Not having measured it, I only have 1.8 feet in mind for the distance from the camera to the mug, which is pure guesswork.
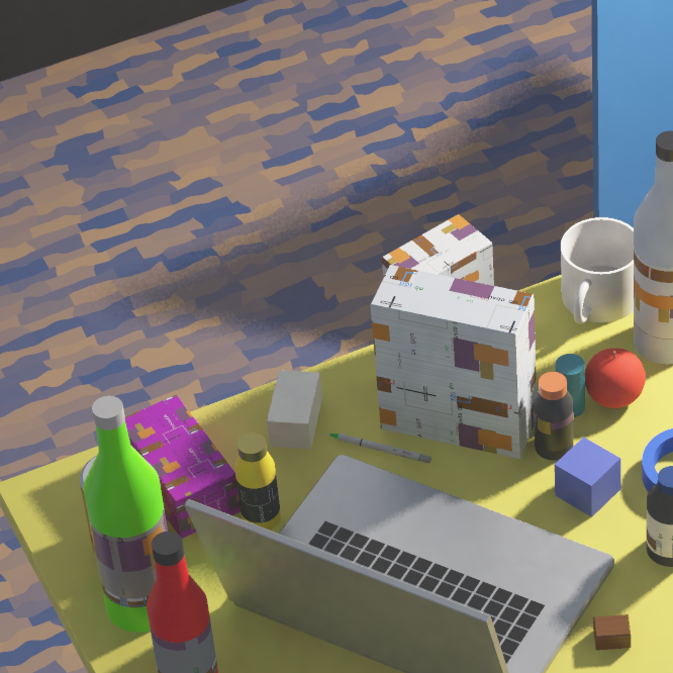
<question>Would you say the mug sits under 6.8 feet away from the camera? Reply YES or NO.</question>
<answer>NO</answer>
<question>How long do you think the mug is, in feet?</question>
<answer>~0.4 feet</answer>
